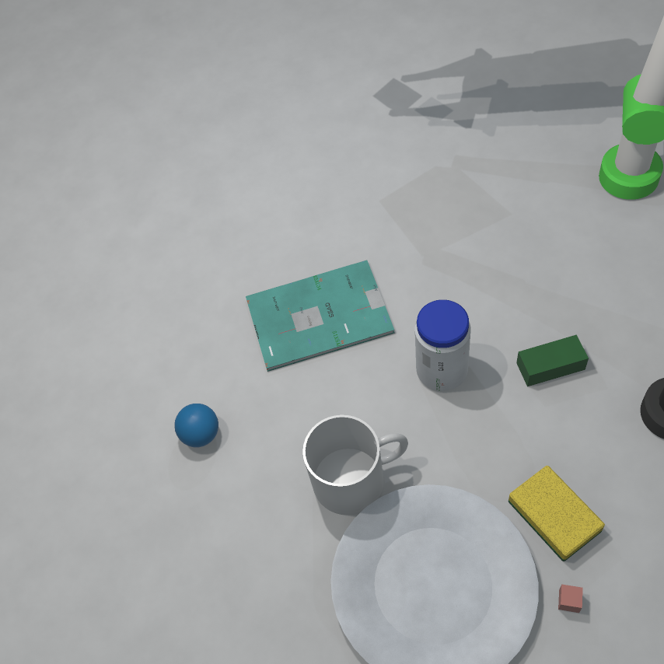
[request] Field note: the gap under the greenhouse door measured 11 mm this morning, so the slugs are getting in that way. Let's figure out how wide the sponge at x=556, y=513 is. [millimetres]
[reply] Around 66 mm
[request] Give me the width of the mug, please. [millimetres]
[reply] Around 105 mm
